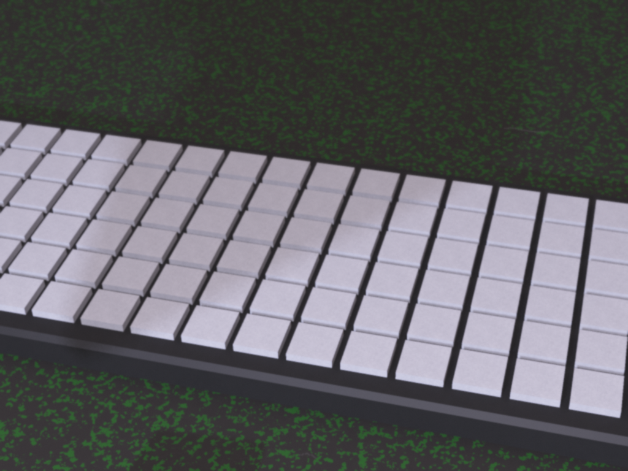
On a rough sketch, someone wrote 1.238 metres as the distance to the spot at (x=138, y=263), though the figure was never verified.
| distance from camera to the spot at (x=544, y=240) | 0.429 metres |
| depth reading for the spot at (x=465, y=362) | 0.38 metres |
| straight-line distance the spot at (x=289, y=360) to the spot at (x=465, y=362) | 0.059 metres |
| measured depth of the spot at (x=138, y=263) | 0.425 metres |
